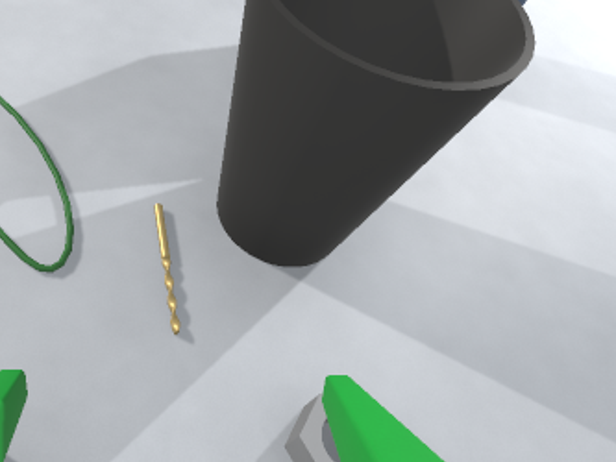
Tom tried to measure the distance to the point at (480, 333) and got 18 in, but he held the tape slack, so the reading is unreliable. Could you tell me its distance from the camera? 10.2 in
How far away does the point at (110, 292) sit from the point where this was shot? 7.9 in
